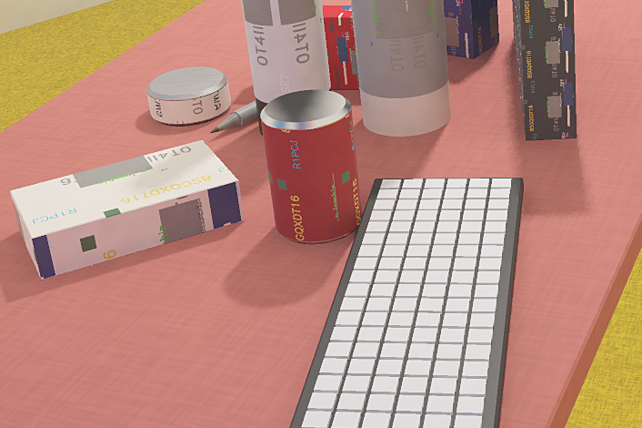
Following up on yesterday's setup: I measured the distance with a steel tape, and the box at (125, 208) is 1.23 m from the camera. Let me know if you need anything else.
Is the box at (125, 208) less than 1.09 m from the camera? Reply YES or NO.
NO
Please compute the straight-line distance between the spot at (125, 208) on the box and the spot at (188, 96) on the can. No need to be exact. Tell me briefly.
0.31 m
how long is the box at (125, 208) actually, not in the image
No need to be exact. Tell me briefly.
0.22 m.
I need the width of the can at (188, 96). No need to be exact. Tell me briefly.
0.1 m wide.
